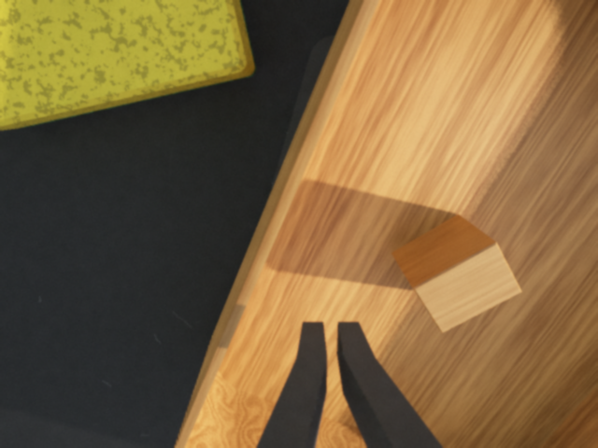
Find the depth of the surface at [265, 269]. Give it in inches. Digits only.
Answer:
7.3
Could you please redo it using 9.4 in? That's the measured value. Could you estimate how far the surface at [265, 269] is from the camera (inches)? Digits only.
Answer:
9.4
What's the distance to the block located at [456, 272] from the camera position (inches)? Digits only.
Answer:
7.4
